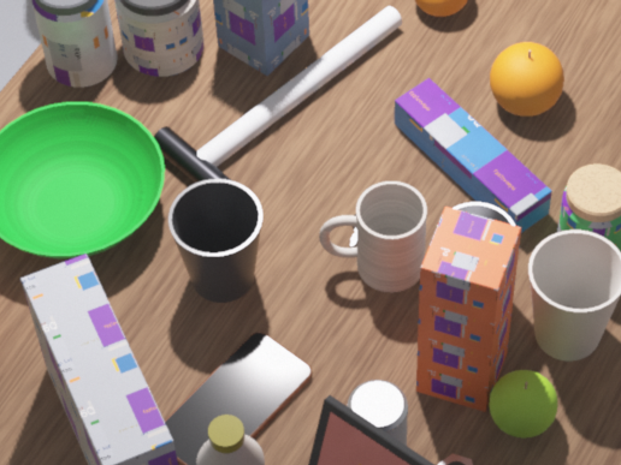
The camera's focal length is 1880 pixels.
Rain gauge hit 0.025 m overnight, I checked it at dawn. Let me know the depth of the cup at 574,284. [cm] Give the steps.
Real size ~ 12.9 cm
Edges: (577, 231), (577, 359)
Size in the image = 359 - 231 = 128 px
Distance from the camera = focal length * real size / size in the image = 1880 * 12.9 / 128 = 189.5 cm
